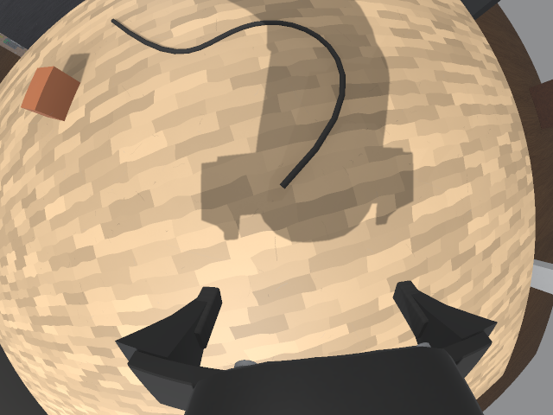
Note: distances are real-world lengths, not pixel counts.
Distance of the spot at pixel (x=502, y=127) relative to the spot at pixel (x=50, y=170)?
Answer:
roughly 40.4 cm
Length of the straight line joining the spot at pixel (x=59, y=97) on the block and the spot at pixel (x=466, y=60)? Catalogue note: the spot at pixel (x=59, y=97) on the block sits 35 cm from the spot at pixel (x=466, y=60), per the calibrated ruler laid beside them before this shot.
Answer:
35 cm
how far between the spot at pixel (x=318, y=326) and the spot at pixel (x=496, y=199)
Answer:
roughly 18.9 cm
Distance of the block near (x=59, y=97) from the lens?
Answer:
roughly 9 cm
